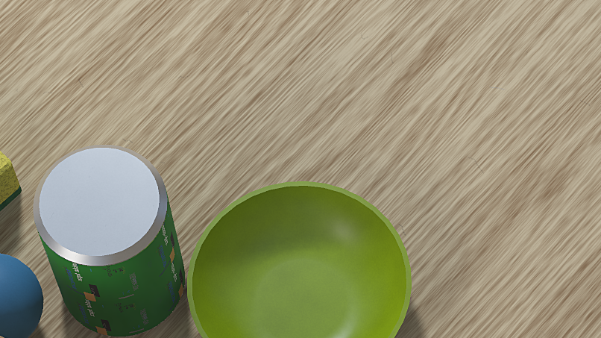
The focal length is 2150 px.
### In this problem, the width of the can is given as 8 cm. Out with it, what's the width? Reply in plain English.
8 cm

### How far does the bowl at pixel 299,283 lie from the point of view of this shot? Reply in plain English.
The depth is 142 cm.

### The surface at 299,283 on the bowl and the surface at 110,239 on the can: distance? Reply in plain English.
I get 16 cm.

